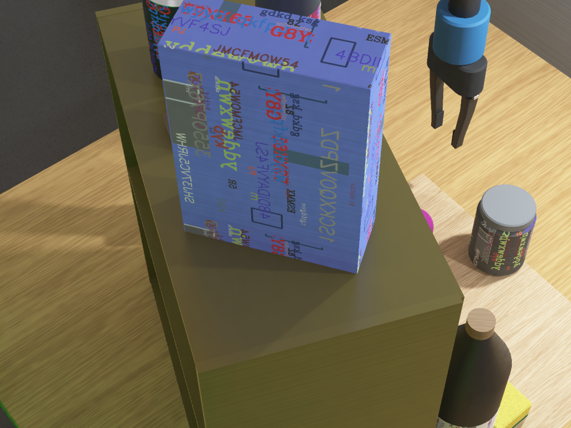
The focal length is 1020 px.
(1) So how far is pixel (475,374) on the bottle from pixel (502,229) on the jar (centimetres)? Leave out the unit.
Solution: 35.4
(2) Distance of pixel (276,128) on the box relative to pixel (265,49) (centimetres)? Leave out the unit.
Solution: 6.4
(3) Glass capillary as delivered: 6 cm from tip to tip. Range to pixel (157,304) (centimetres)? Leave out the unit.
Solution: 144.2
